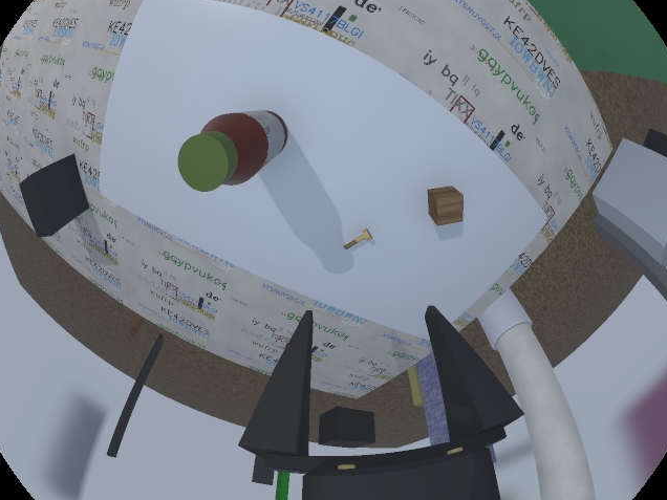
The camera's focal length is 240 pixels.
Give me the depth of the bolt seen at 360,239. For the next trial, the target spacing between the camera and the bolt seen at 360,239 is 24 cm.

24.5 cm.

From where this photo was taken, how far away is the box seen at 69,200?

18.8 cm.

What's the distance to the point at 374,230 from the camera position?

24.8 cm.

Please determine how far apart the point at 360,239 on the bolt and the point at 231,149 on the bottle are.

16.4 cm.

